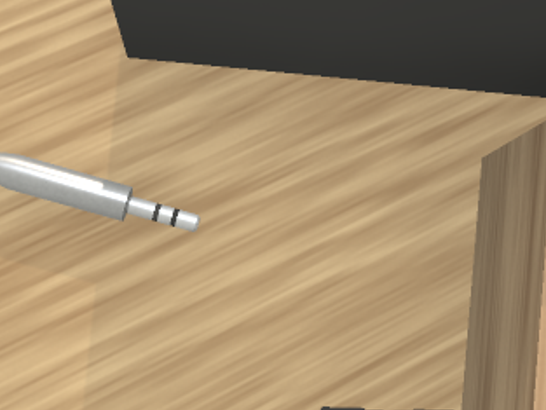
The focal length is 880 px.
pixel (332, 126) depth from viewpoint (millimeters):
184
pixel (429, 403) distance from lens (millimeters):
178
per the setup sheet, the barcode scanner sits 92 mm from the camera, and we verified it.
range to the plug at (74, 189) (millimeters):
172
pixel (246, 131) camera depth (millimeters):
183
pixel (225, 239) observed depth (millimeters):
180
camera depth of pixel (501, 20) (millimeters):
144
